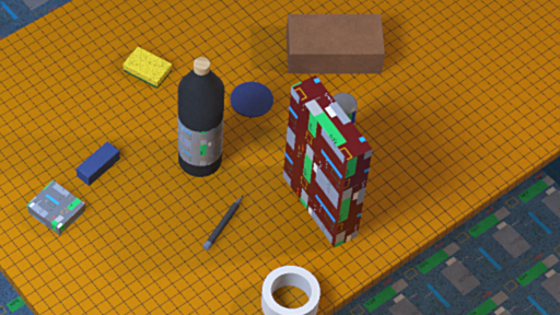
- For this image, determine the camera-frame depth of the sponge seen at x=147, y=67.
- 3.19 meters
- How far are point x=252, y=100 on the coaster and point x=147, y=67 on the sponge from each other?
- 0.23 meters
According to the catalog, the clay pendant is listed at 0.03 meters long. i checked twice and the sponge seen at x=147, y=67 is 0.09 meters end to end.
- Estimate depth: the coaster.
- 3.14 meters
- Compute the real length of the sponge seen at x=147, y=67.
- 0.09 meters
